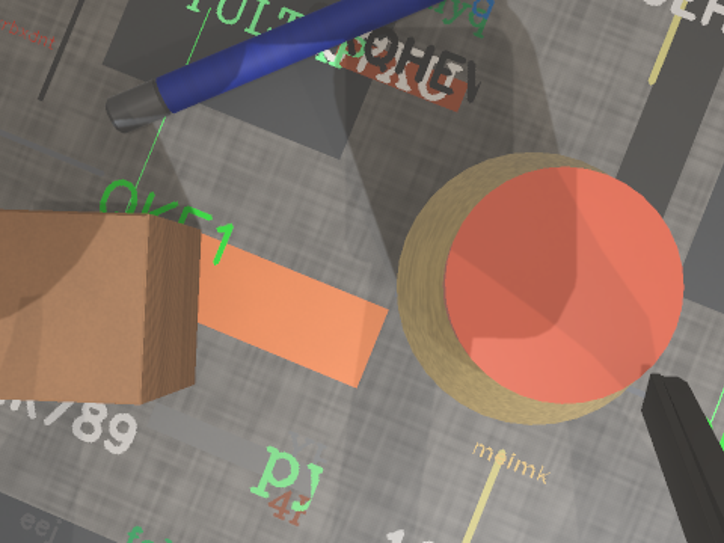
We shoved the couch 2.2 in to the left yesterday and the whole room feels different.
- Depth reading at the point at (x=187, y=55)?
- 7.9 in
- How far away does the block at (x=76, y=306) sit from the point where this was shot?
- 6.3 in
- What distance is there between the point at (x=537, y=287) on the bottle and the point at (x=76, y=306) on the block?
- 4 in
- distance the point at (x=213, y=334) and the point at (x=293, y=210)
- 1.4 in
